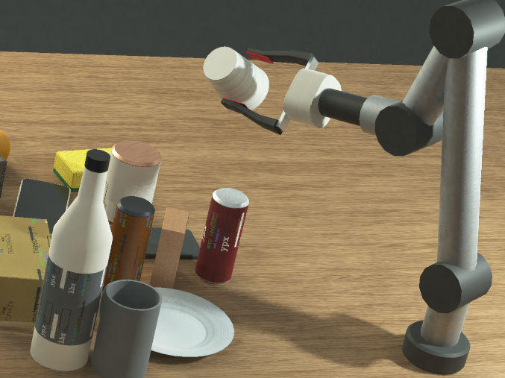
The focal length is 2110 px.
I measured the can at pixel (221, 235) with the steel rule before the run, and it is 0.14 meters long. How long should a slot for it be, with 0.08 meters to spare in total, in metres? It works out to 0.22 meters.
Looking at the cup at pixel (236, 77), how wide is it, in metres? 0.07 meters wide.
